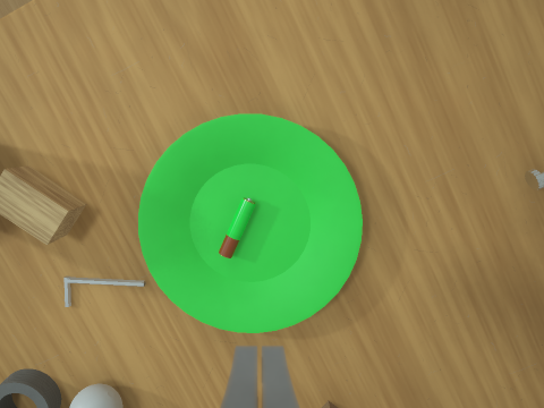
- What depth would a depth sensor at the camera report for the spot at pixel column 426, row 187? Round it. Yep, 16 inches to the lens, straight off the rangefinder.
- Using the given value, 16 inches.
